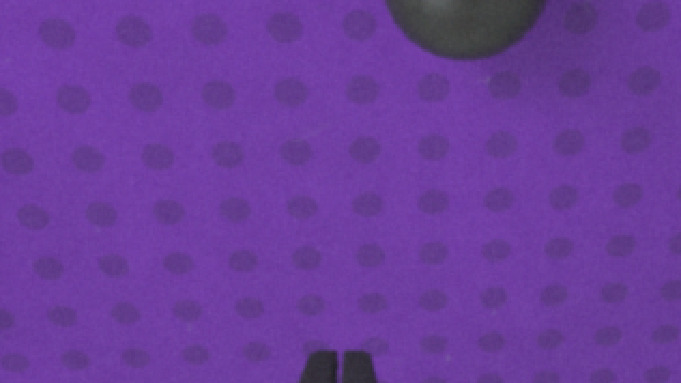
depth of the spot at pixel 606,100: 27 centimetres
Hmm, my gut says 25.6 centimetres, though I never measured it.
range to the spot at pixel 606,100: 27 centimetres
